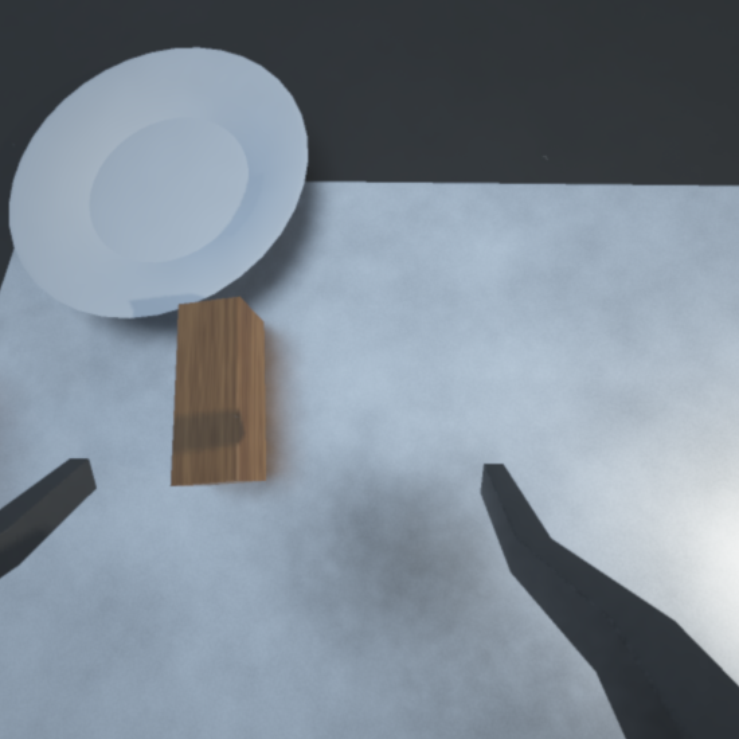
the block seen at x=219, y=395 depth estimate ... 16.5 cm
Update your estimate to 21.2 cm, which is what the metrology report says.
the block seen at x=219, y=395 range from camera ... 21.2 cm
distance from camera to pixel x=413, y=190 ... 27.5 cm
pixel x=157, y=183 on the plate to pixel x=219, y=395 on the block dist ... 18 cm
